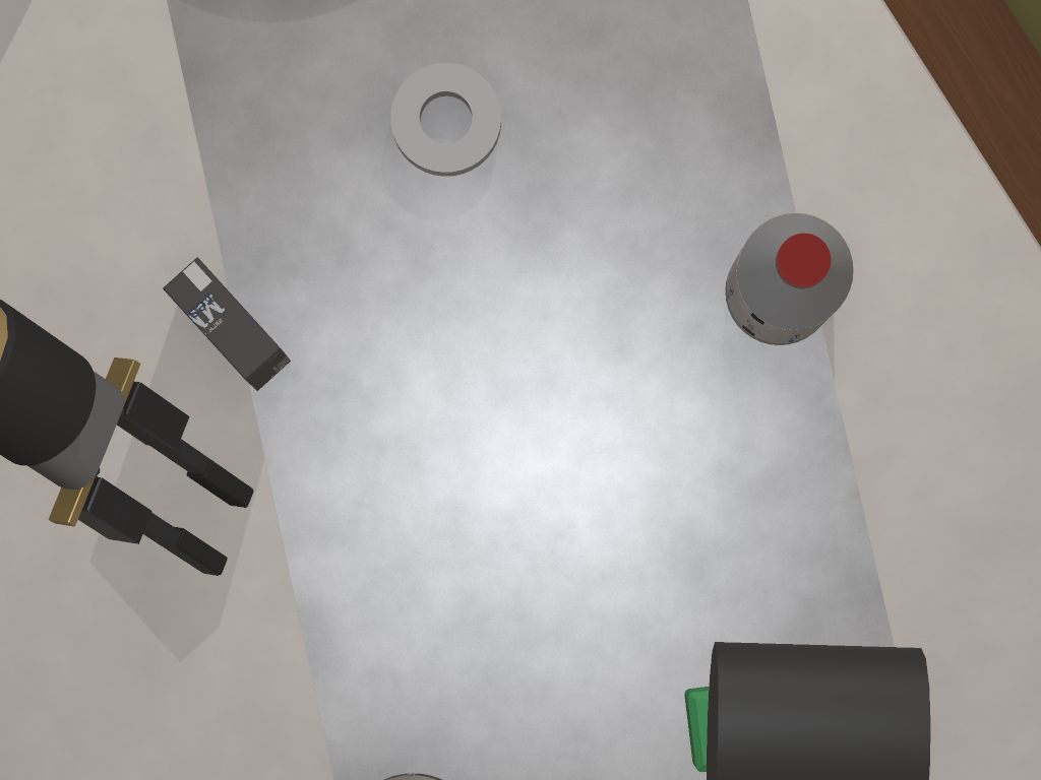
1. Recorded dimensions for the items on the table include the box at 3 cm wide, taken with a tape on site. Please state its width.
It's 3 cm.
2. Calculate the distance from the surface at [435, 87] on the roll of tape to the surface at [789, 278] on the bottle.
33 cm
